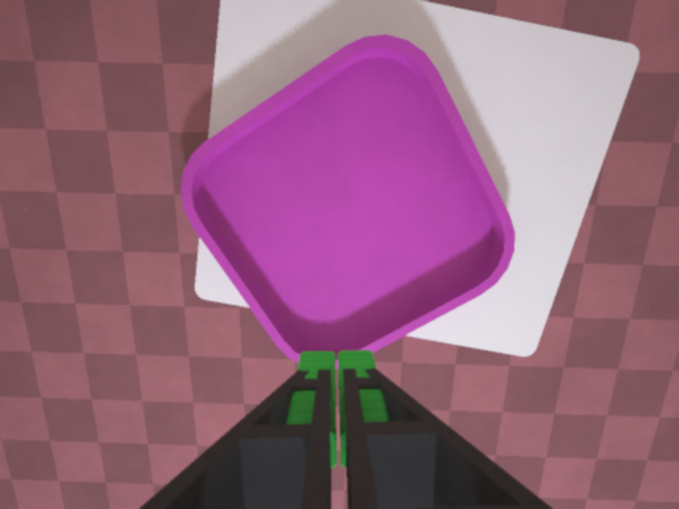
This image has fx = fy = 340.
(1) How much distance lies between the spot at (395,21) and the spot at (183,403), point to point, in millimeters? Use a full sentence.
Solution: Between the spot at (395,21) and the spot at (183,403), the distance is 327 millimeters.
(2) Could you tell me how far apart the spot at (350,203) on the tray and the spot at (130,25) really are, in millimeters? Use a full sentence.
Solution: The Euclidean distance from the spot at (350,203) on the tray to the spot at (130,25) measures 182 millimeters.
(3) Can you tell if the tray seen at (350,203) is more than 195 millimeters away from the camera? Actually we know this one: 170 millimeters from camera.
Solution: No
